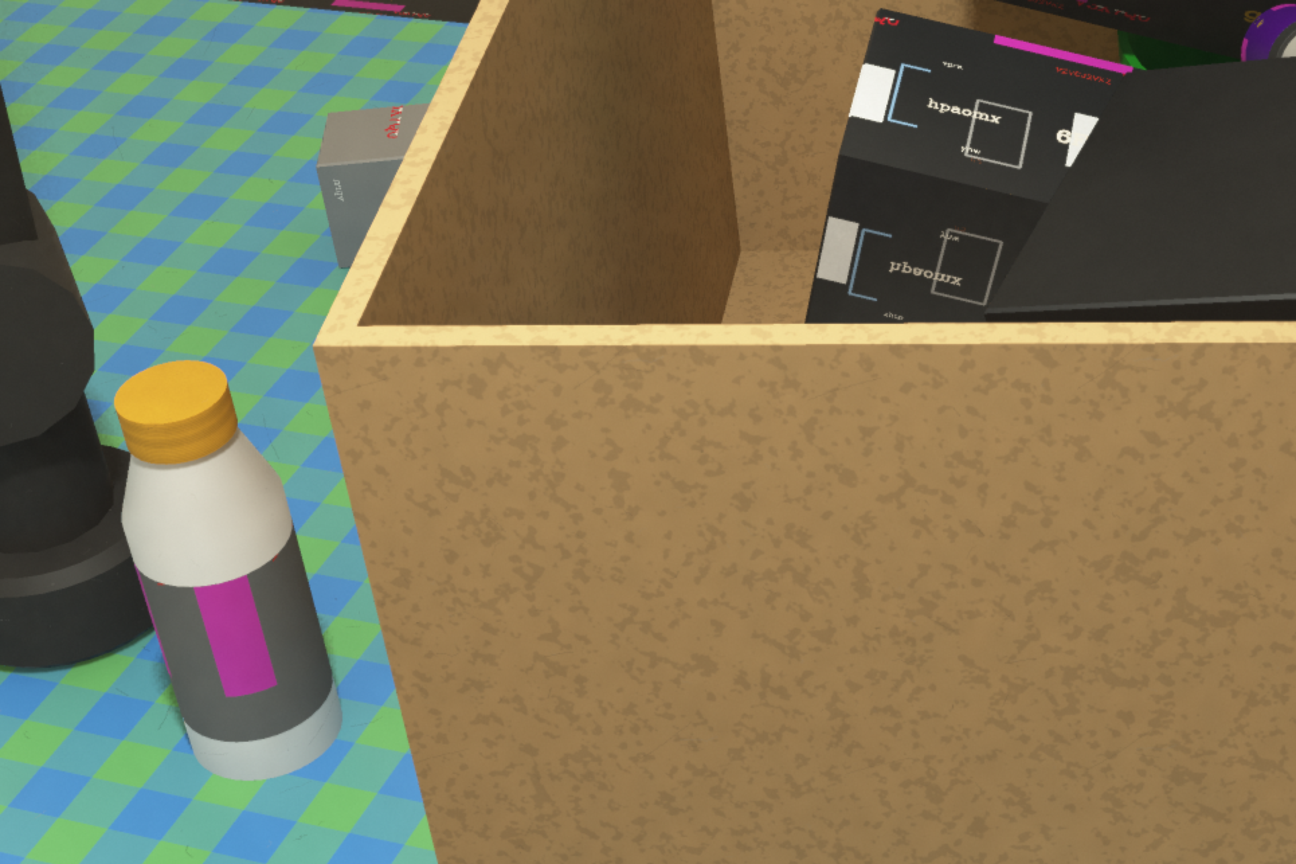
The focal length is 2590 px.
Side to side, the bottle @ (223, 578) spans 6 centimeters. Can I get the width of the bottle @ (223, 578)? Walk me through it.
Actual size = 6.0 cm (your figure)
So the width is 6.0 cm.
